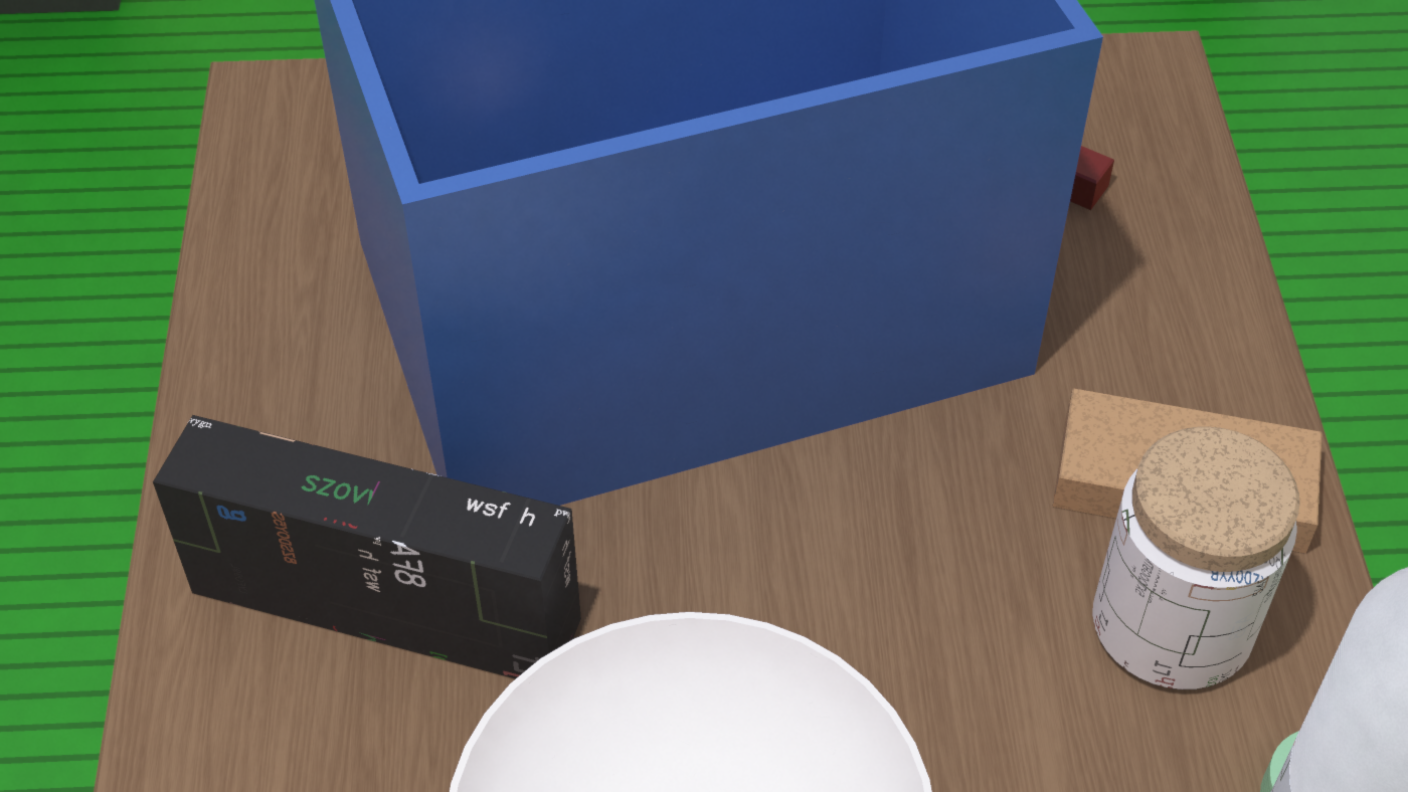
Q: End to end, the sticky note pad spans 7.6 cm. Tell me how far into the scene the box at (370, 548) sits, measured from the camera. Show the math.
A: Real size ≈ 18.7 cm
Endpoints: (158, 498), (579, 602)
Size in pixels = √((579 − 158)² + (602 − 498)²) = 434 px
Focal length ≈ 1990 px
Depth = focal length × real size ÷ size in pixels = 1990 × 18.7 ÷ 434 = 85.7 cm
